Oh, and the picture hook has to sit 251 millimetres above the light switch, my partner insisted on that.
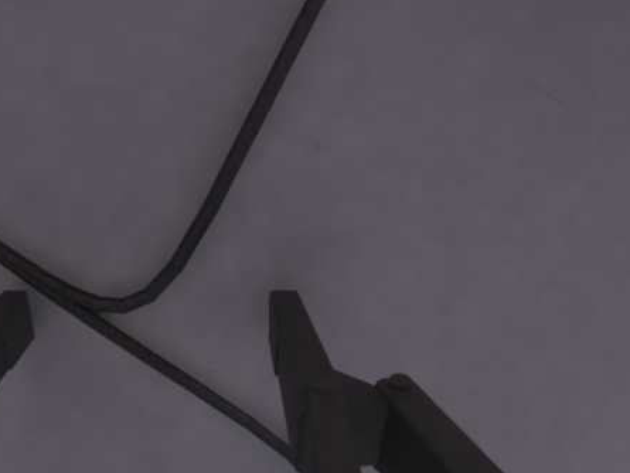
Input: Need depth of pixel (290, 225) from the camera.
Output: Around 136 millimetres
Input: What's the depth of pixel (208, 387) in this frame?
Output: Around 149 millimetres
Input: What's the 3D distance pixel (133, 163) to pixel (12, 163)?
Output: Around 36 millimetres
